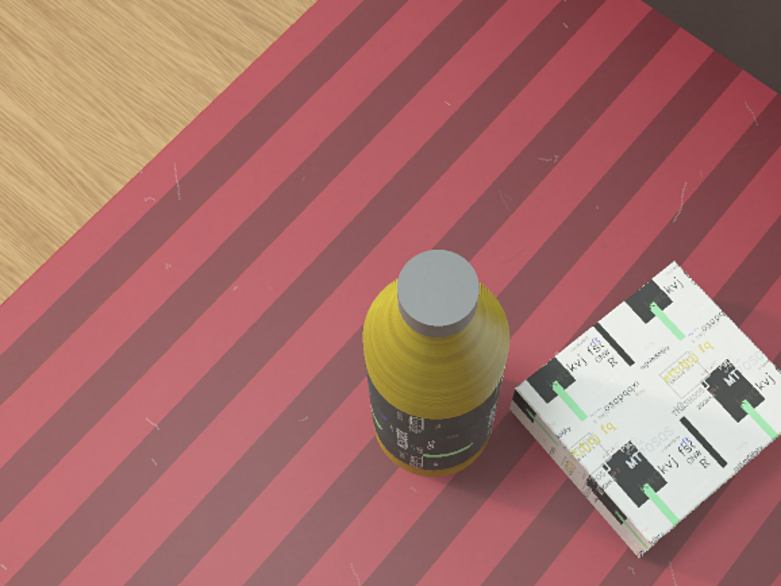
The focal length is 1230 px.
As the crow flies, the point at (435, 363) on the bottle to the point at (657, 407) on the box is 6 in.
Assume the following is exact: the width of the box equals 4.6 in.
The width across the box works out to 4.6 in.
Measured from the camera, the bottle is 20 in away.
